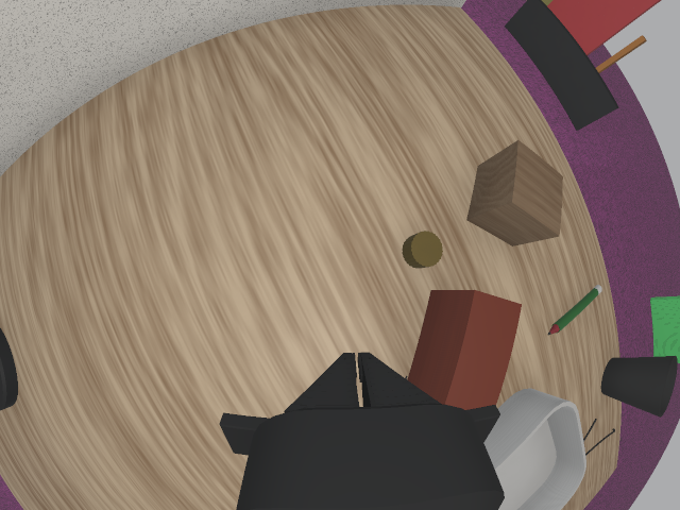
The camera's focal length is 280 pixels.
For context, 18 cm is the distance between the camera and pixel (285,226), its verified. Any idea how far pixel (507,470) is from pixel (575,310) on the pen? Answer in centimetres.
17.1 cm.
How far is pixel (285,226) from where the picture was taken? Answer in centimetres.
18 cm.
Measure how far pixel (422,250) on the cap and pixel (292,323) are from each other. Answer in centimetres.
9.5 cm.
